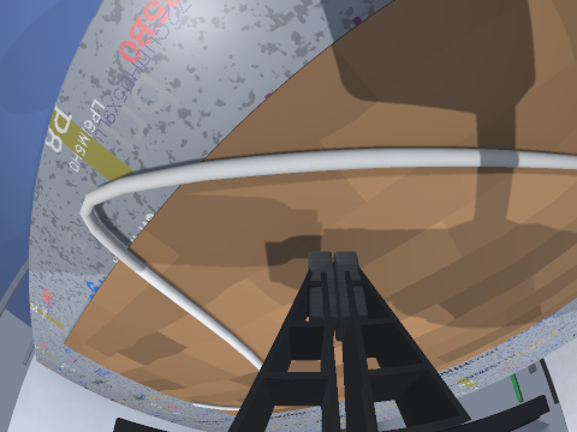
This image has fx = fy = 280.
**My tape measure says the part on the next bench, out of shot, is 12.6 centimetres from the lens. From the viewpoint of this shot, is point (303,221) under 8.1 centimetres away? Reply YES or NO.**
NO

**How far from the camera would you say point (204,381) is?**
around 23.2 centimetres

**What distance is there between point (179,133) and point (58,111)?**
around 5.3 centimetres

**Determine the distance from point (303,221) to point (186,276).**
around 6.4 centimetres

